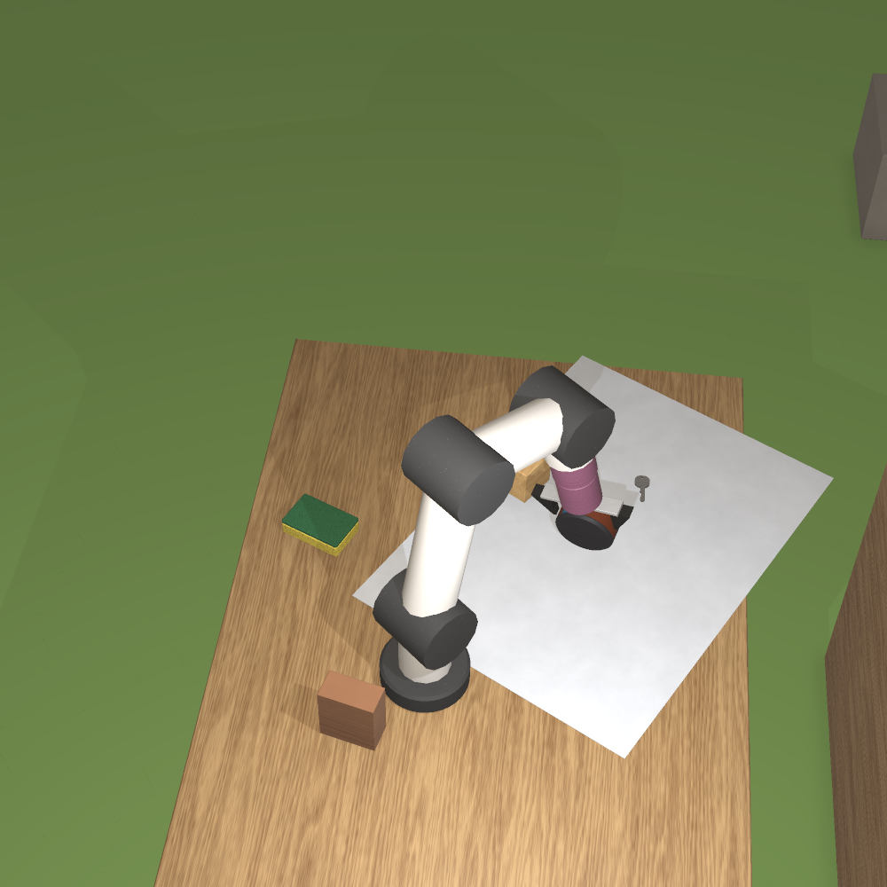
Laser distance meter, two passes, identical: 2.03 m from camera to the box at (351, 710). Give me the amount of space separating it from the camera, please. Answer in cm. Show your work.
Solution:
Distance from the camera = 203.0 cm, as given
Answer: 203.0 cm
